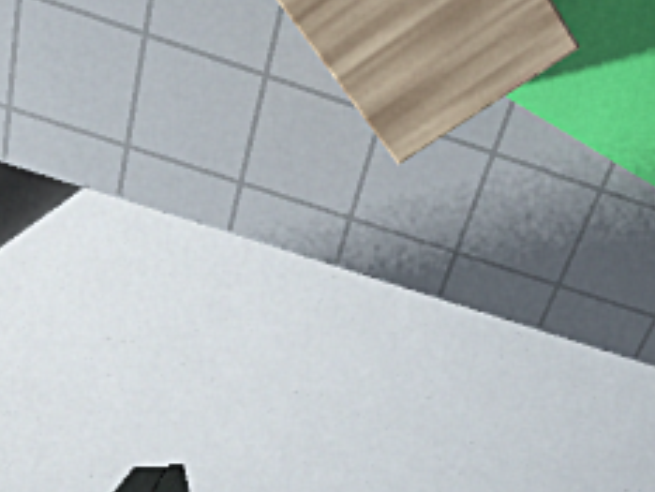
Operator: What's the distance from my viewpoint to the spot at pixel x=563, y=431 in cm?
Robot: About 97.1 centimeters from the camera.
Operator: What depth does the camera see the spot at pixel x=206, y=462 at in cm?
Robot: About 110 centimeters.
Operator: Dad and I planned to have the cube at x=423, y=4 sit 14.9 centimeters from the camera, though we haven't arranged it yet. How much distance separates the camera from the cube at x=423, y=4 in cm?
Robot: I'd estimate 13.8 centimeters.
